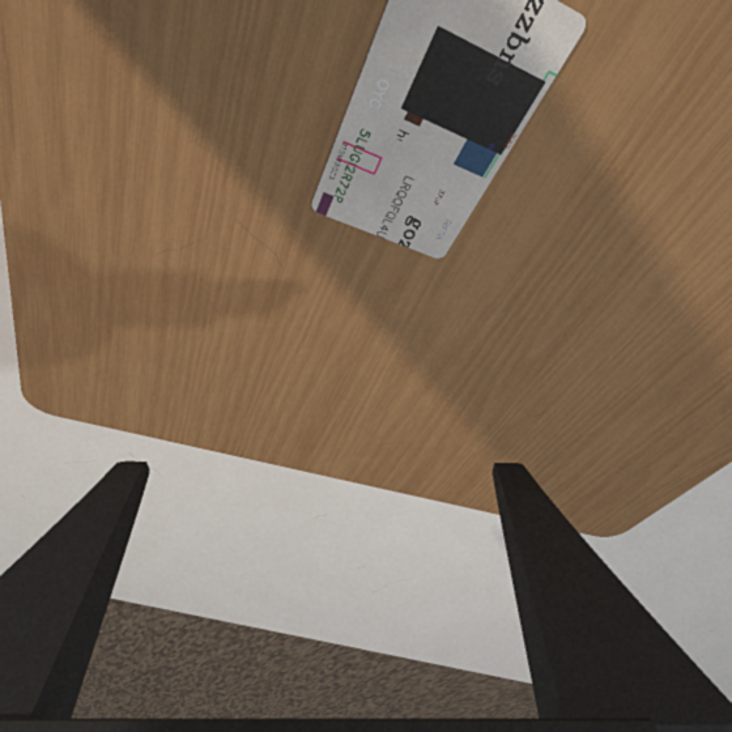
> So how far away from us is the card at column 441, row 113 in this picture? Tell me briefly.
I'd estimate 164mm.
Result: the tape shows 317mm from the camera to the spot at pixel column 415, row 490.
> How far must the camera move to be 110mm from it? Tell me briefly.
That comes to 207mm.
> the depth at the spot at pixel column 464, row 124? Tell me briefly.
It's 167mm away.
